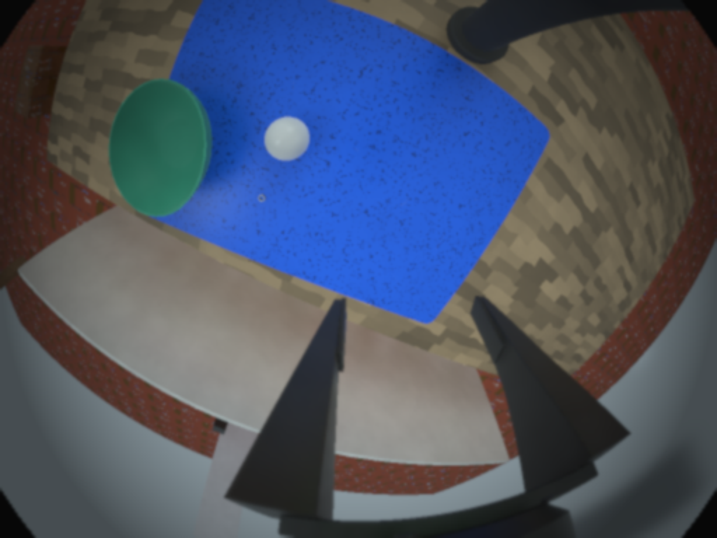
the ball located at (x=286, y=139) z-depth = 26.7 cm
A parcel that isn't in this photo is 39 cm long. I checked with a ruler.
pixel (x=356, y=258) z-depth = 40.8 cm
